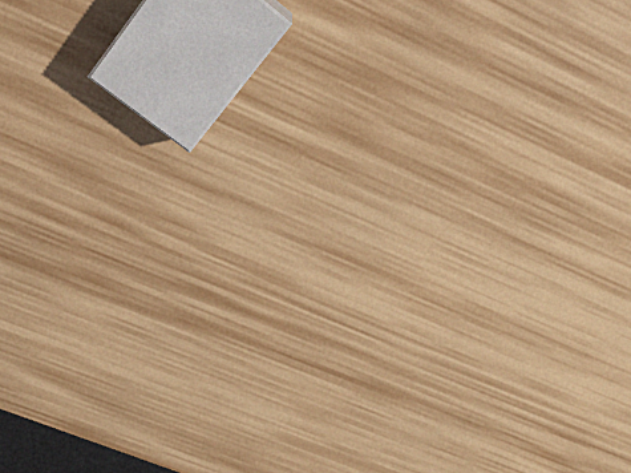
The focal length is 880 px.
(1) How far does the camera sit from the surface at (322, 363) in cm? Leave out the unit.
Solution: 42.7
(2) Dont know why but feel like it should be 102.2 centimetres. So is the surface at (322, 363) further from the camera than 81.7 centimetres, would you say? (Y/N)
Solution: N
